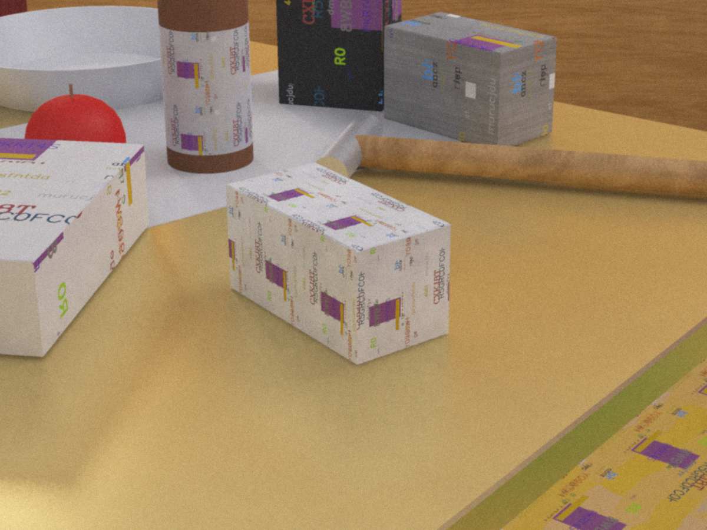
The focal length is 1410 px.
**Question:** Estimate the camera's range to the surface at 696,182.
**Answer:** 102 cm

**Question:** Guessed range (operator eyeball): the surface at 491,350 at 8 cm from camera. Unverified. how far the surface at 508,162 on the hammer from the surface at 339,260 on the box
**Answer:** 31 cm

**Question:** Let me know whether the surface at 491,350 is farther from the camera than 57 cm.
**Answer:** yep

